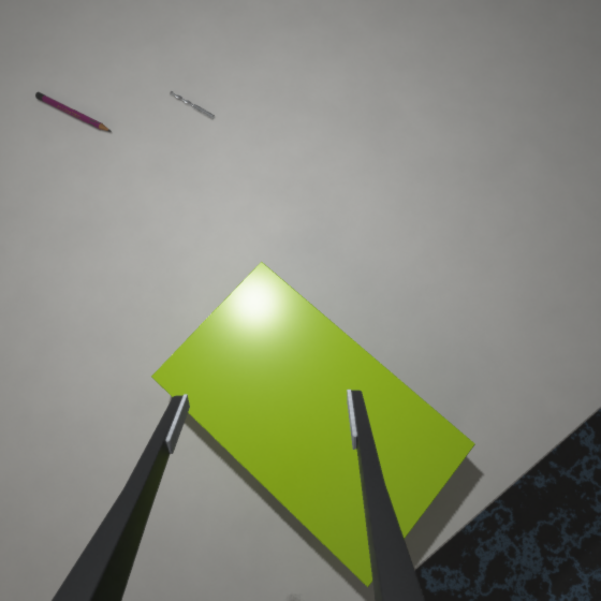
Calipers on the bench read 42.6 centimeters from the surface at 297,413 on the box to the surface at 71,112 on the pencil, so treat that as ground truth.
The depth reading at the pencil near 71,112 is 49.8 centimeters.
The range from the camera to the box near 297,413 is 35.6 centimeters.
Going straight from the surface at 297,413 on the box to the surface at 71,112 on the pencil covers 42.6 centimeters.
